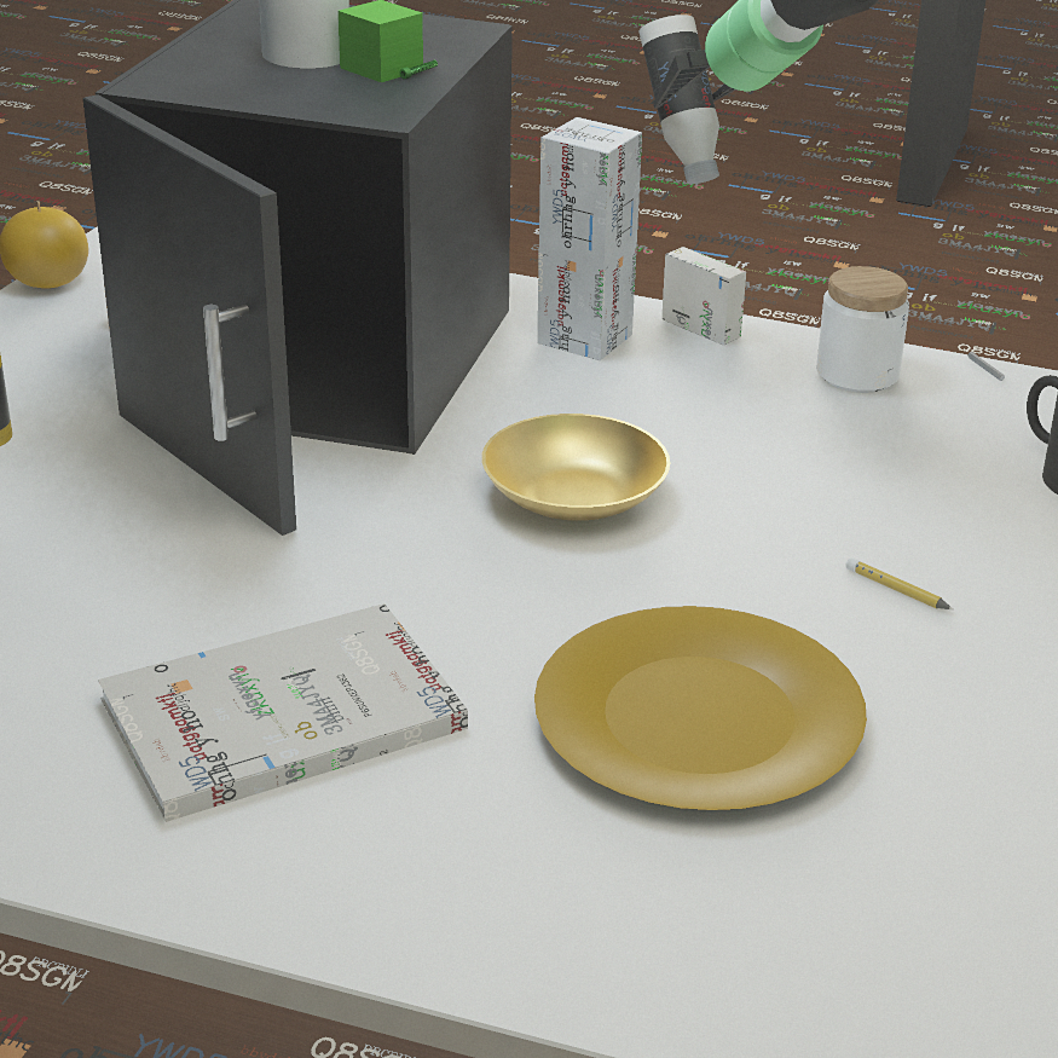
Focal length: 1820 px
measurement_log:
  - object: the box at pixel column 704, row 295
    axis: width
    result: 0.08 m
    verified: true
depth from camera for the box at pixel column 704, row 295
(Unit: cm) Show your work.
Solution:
Physical size = 8.0 cm (from the question)
Endpoints: (664, 280), (743, 311)
Size in the image = √((743 - 664)² + (311 - 280)²) = 85 px
Distance = focal length × physical size / size in the image = 1820 × 8.0 / 85 = 171.3 cm
